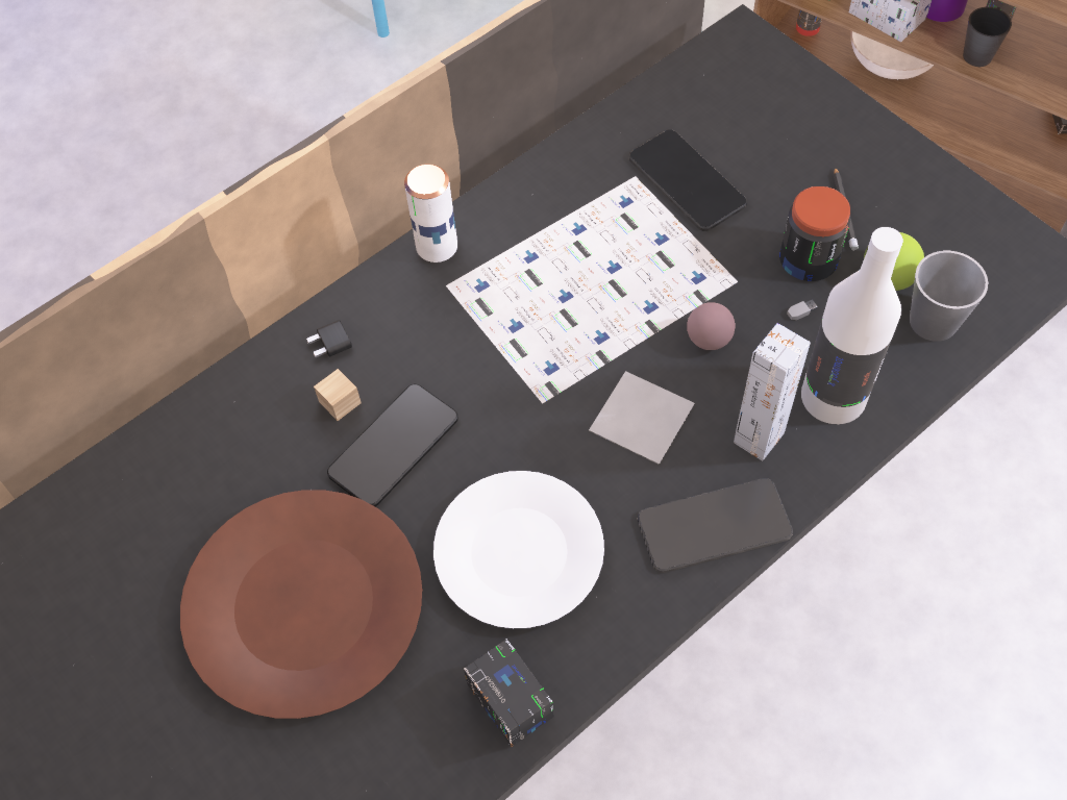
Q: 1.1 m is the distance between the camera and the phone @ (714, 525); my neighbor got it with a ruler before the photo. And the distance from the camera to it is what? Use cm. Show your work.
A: Depth ≈ 110.0 cm (your figure)
There's nothing to calculate: the depth is 110.0 cm.
